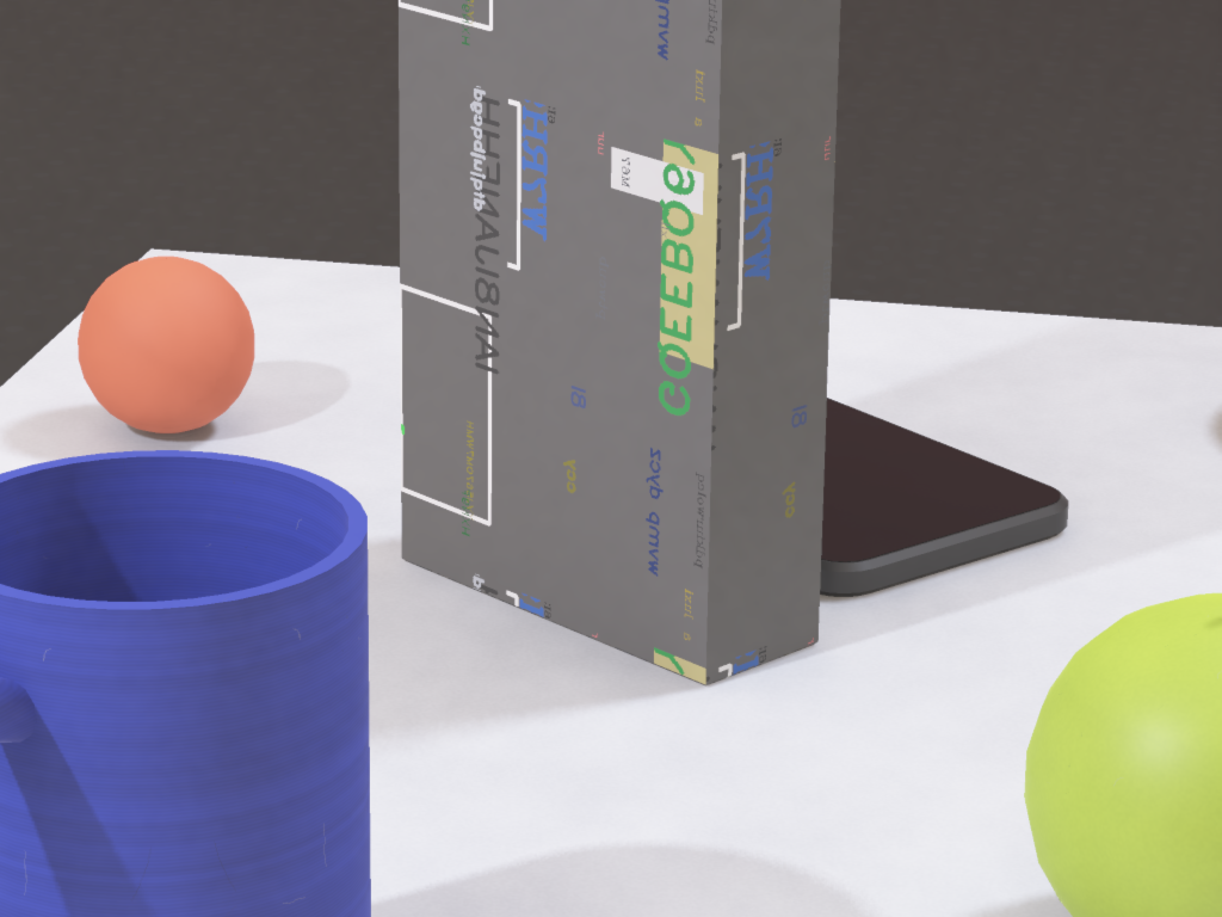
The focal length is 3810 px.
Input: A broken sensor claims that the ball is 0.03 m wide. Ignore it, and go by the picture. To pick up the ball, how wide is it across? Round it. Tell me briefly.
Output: Around 0.04 m across.
